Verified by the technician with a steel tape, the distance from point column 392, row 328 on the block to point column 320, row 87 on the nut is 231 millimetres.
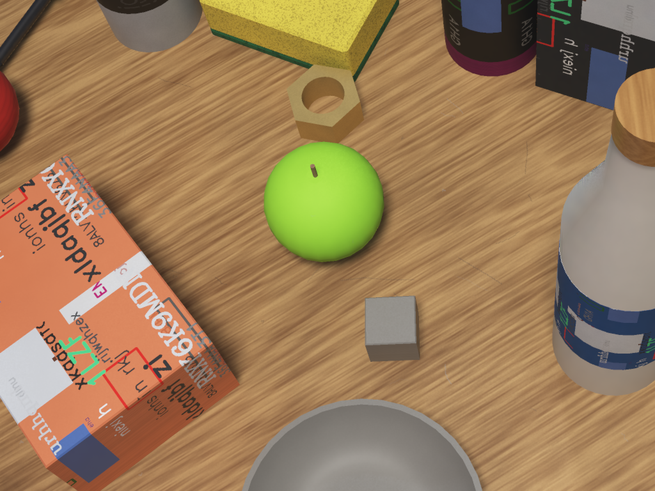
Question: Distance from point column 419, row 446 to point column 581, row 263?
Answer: roughly 215 millimetres

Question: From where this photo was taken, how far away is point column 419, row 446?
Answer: roughly 827 millimetres

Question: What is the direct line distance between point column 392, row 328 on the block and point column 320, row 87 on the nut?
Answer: 231 millimetres

